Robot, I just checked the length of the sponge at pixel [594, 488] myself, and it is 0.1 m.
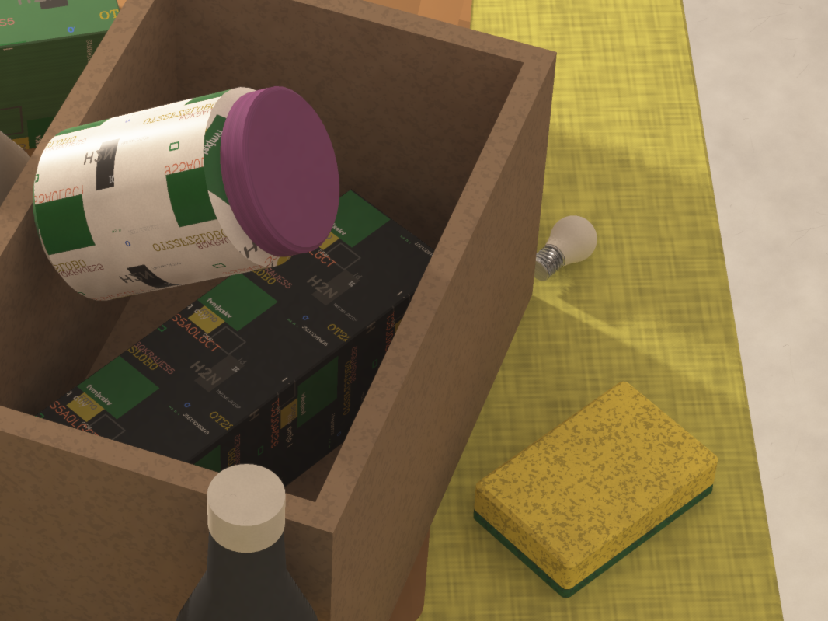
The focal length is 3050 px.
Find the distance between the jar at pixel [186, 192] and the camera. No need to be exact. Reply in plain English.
1.3 m.
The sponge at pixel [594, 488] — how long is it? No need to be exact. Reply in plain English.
0.1 m.
